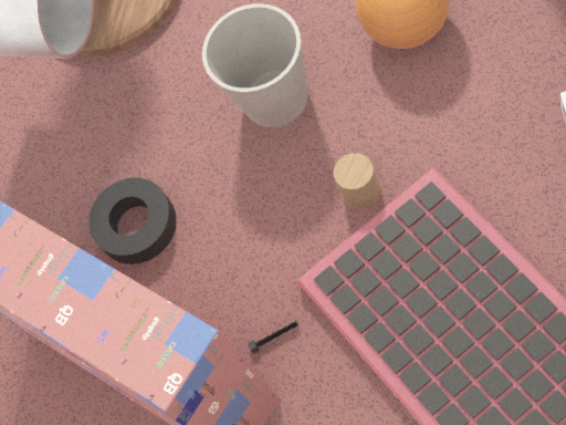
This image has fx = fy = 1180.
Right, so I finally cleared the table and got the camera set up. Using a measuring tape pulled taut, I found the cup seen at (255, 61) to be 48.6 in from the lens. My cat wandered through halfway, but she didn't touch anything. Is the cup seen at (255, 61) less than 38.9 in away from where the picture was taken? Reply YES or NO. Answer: NO.
